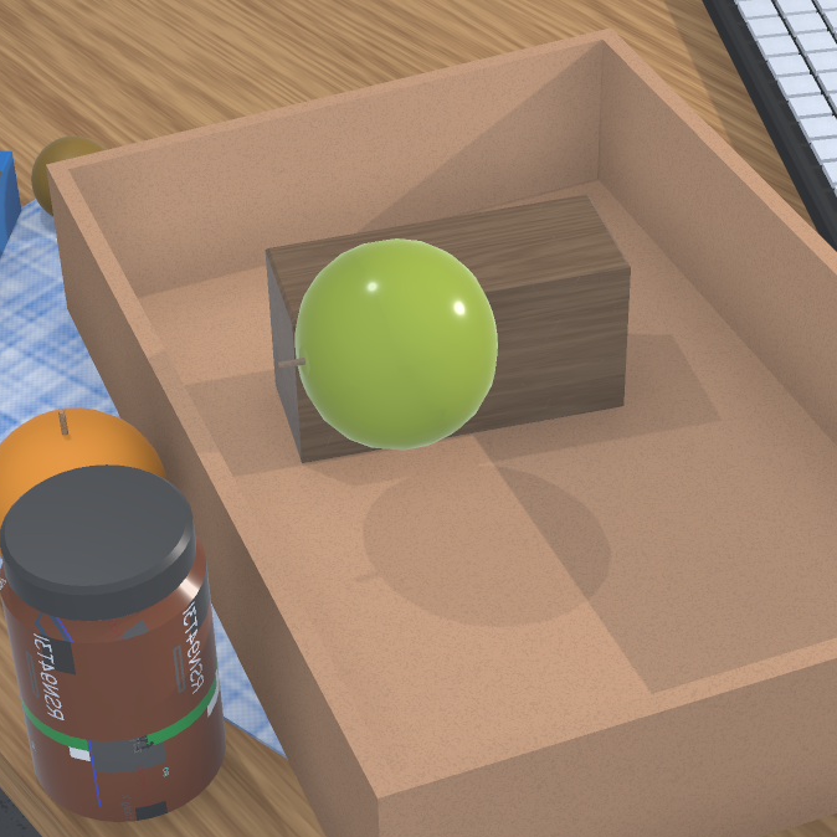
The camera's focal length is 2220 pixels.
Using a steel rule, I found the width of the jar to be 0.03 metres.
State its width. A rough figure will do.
0.03 metres.
